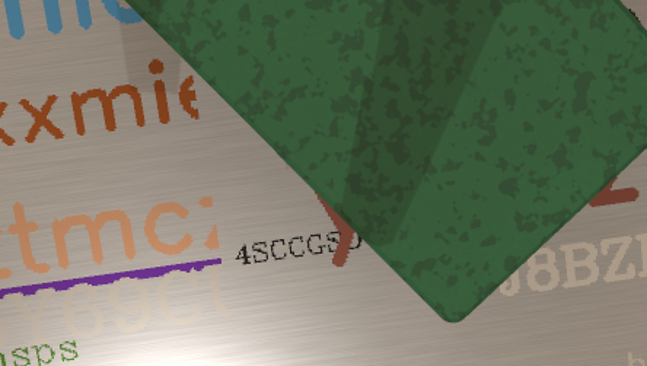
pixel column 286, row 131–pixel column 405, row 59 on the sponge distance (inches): 0.9
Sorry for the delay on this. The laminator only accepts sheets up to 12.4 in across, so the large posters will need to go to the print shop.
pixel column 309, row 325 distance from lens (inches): 9.1
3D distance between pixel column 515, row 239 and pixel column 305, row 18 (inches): 2
